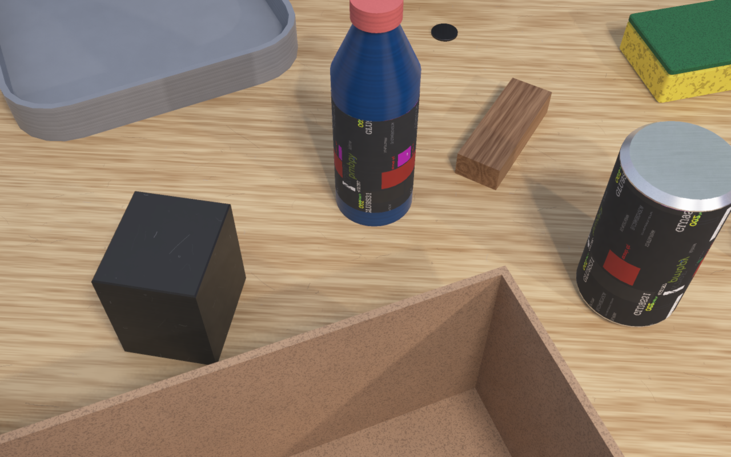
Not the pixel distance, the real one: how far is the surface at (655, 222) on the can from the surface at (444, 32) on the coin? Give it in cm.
32.2 centimetres
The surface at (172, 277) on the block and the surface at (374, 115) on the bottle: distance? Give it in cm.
roughly 15 centimetres
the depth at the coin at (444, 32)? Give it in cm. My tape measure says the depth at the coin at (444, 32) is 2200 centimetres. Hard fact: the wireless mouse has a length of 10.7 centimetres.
That 2200 centimetres doesn't fit this picture. I'd estimate 67.7 centimetres.
